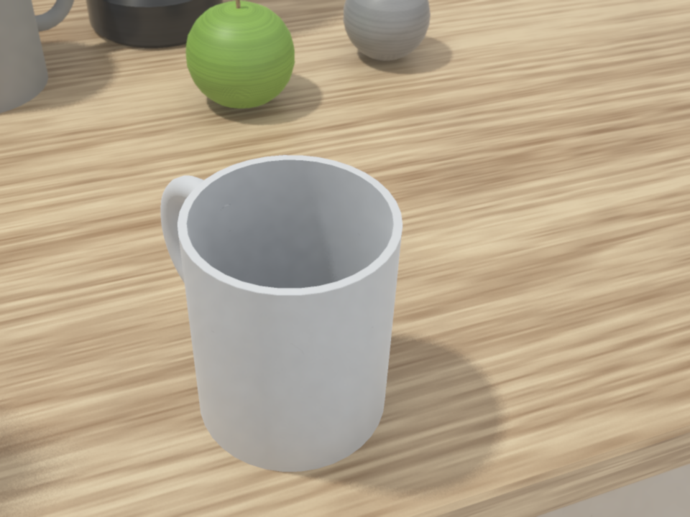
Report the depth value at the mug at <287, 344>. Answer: Its depth is about 26.8 centimeters.
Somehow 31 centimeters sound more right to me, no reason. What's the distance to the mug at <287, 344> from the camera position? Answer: Its depth is about 26.8 centimeters.
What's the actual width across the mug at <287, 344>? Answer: roughly 7.3 centimeters
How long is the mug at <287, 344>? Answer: Approximately 11.7 centimeters.
